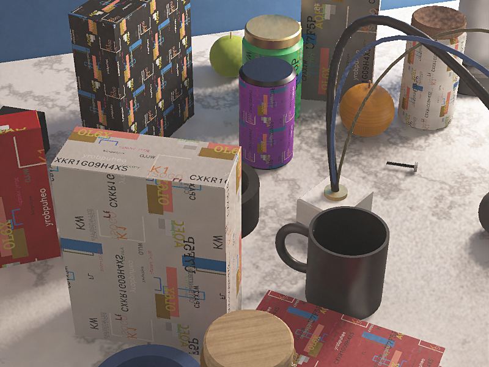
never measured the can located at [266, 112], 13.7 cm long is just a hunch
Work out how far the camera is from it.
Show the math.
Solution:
Real span: about 13.3 cm
Edge pixels: (267, 57), (267, 169)
Apparent span = 169 - 57 = 112 px
Focal length: about 900 px
Depth = focal length * real span / apparent span = 900 * 13.3 / 112 = 106.9 cm
